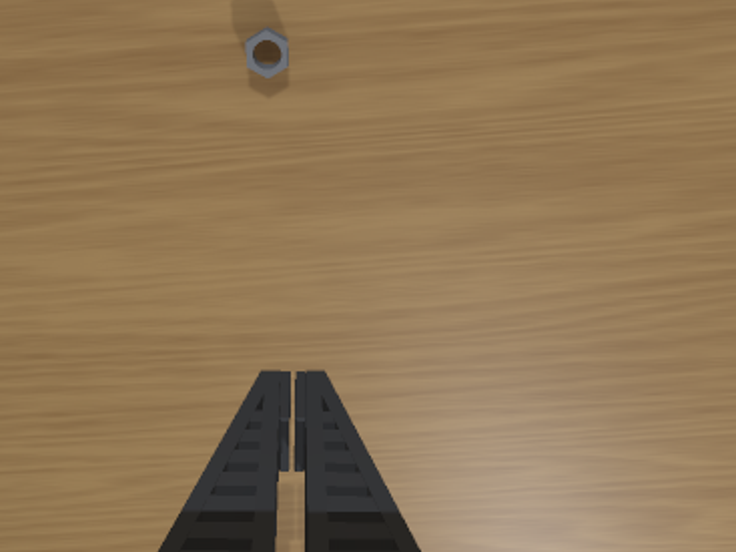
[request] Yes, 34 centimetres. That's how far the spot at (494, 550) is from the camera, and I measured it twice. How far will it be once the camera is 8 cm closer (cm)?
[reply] 26 cm
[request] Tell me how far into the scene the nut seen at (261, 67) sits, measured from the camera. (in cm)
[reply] 21.5 cm
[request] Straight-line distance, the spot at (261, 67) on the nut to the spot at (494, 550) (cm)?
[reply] 24.8 cm
